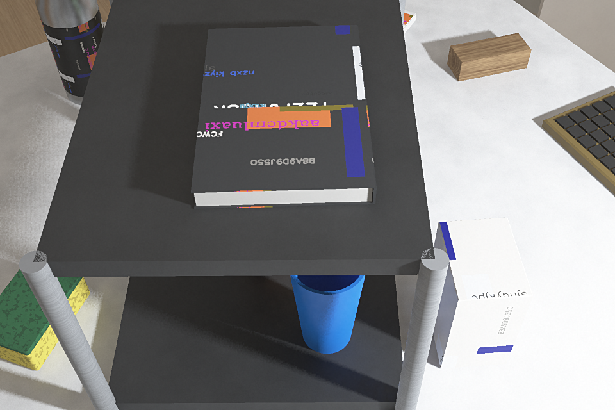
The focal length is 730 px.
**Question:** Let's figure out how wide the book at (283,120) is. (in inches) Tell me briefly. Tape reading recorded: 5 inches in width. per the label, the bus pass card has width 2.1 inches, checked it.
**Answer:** 5 inches

